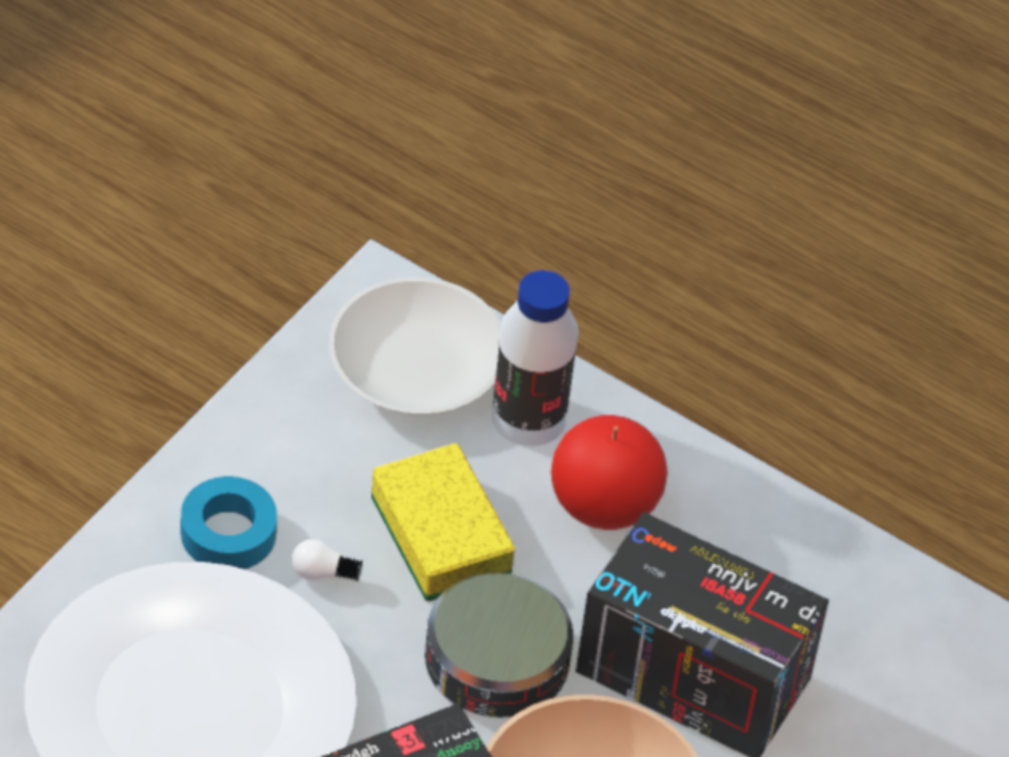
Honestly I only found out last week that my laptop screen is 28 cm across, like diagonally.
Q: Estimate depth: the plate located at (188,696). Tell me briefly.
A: About 225 cm.
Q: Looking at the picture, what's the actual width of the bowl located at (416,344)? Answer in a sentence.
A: It's about 10 cm across.
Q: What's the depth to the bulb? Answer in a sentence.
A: It's roughly 229 cm from the lens.
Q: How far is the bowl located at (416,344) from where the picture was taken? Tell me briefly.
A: 241 cm, roughly.
